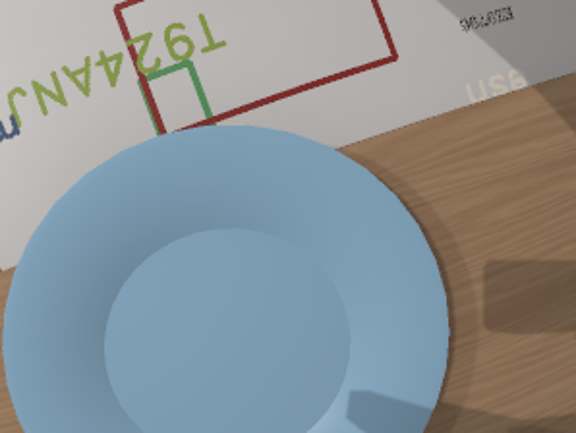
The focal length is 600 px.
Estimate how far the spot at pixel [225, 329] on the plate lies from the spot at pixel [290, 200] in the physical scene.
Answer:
approx. 2 inches
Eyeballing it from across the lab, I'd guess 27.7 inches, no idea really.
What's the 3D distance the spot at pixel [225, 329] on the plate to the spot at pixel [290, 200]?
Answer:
approx. 2 inches
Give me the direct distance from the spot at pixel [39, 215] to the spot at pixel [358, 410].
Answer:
approx. 5.4 inches
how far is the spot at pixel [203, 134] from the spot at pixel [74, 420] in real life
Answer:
approx. 4.4 inches
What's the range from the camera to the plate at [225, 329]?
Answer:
approx. 8.2 inches
